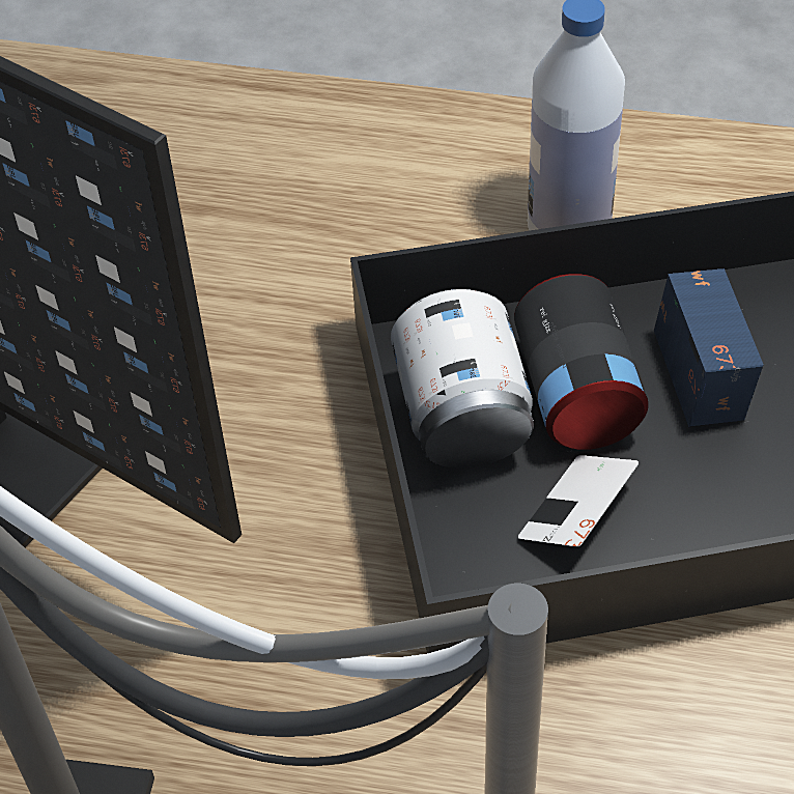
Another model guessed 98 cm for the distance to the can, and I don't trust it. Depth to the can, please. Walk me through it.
True size ≈ 7.3 cm
Edge pixels: (530, 378), (628, 344)
Apparent size = √((628 - 530)² + (378 - 344)²) = 104 px
Focal length ≈ 1670 px
Depth = focal length × true size / apparent size = 1670 × 7.3 / 104 = 117.2 cm
